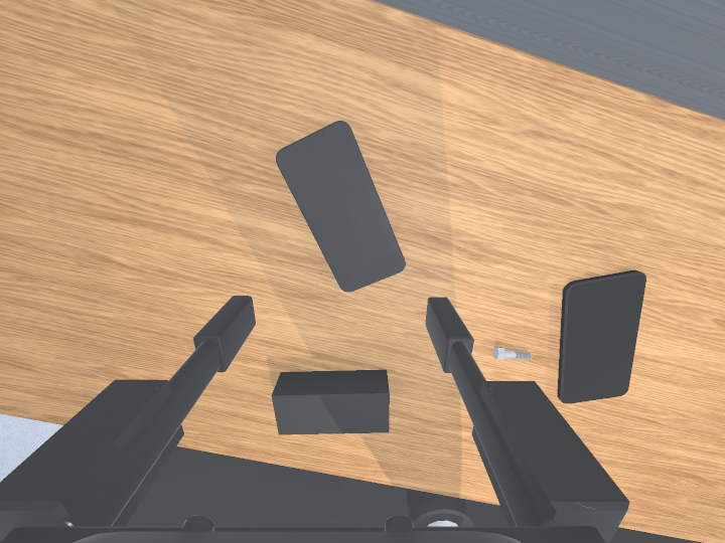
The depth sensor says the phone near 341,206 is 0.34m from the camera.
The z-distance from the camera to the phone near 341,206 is 0.34m.
